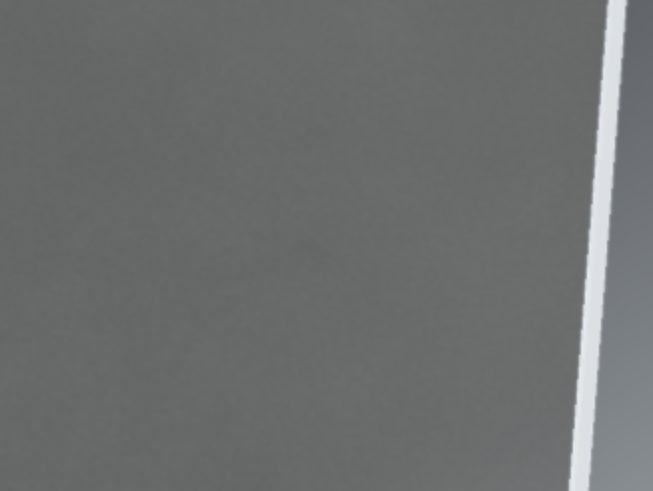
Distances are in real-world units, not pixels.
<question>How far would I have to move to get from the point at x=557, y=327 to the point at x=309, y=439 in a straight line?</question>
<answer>2.9cm</answer>
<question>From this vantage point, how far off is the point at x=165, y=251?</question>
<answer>26.3cm</answer>
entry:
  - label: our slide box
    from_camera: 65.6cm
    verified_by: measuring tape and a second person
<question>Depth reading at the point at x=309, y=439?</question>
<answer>25.5cm</answer>
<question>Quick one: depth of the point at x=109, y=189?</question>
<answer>26.6cm</answer>
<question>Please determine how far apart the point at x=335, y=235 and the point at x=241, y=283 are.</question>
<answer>1.1cm</answer>
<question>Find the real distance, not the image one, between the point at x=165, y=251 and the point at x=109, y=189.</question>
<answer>1cm</answer>
